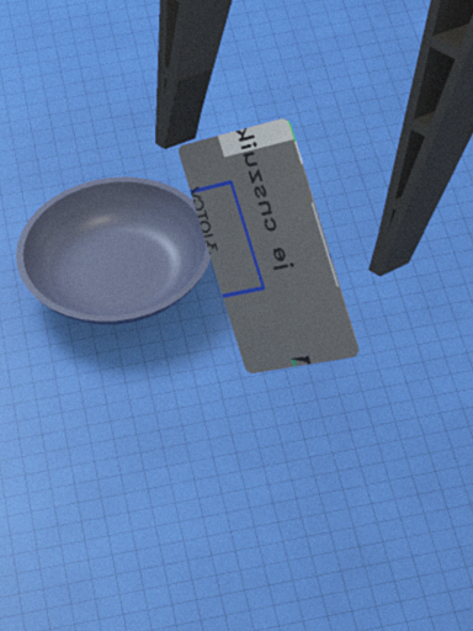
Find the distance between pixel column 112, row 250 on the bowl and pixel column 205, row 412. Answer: about 9.8 centimeters
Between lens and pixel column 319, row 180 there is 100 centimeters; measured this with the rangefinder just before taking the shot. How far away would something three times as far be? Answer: 300 centimeters
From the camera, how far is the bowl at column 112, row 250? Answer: about 97.4 centimeters
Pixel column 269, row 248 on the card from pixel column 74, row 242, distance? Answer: about 21.1 centimeters
